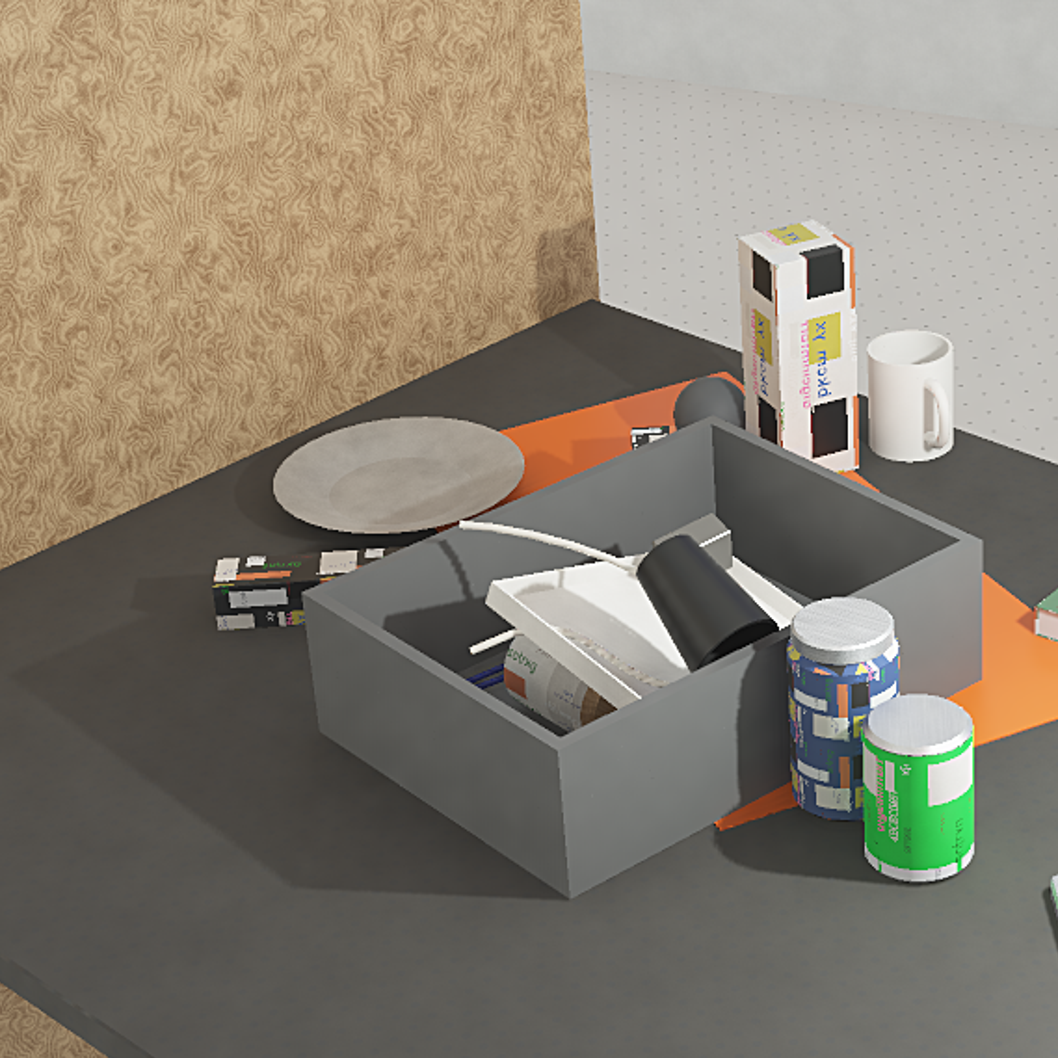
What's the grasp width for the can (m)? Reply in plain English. I'd put it at 0.07 meters.
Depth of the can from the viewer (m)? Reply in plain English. About 1.92 meters.
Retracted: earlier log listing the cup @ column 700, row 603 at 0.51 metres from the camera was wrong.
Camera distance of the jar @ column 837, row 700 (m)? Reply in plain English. Roughly 1.98 meters from the viewpoint.
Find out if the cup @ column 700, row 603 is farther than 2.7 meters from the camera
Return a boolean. False
